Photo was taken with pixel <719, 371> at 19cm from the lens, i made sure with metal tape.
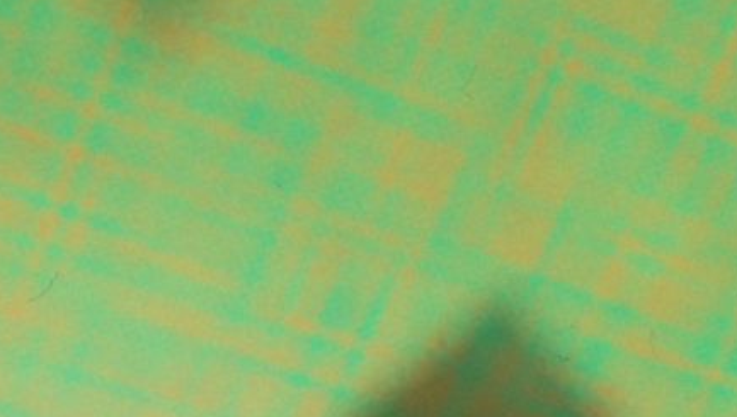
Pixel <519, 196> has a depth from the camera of 18cm.
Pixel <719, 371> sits 19cm from the camera.
